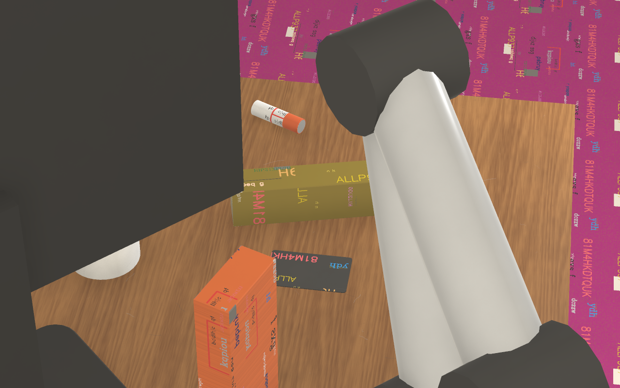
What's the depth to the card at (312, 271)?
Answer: About 71.8 inches.
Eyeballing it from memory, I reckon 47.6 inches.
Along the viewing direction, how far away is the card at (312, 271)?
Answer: It's roughly 71.8 inches from the lens.
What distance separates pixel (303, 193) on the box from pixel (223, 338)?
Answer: 13.5 inches or so.
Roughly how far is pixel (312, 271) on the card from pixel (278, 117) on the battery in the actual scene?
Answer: 9.8 inches or so.
